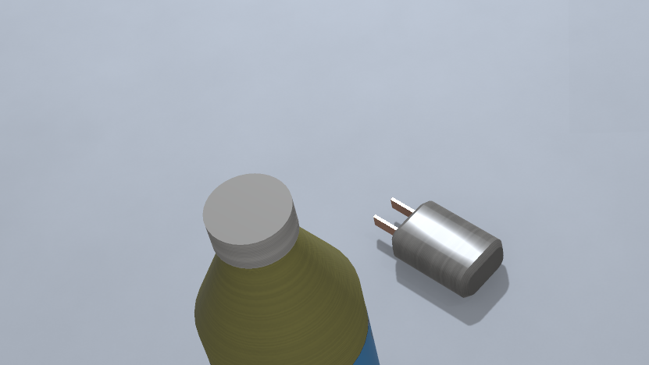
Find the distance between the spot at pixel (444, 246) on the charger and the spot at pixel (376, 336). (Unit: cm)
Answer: 5.1 centimetres
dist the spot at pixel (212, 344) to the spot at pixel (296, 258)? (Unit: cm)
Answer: 4.7 centimetres
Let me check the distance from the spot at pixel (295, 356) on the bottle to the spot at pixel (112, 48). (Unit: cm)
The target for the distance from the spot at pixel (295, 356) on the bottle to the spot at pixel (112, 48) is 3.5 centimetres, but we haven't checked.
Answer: 35 centimetres
